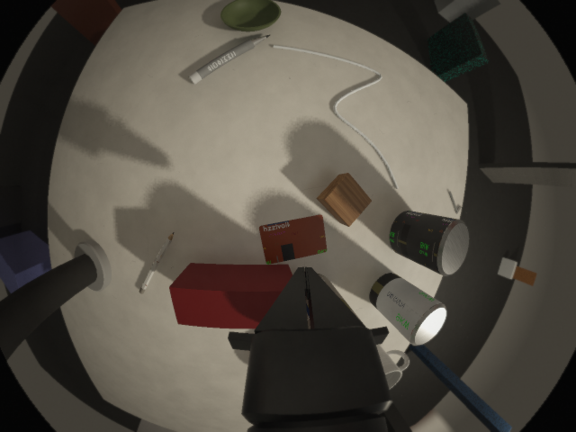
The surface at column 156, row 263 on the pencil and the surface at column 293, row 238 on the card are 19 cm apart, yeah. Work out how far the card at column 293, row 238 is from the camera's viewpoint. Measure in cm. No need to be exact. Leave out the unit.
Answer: 25
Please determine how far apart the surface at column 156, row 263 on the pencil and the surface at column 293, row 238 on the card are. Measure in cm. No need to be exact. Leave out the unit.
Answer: 19
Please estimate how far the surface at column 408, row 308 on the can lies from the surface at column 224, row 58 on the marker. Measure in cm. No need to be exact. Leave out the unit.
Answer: 39
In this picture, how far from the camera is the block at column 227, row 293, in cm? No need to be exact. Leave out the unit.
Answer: 17
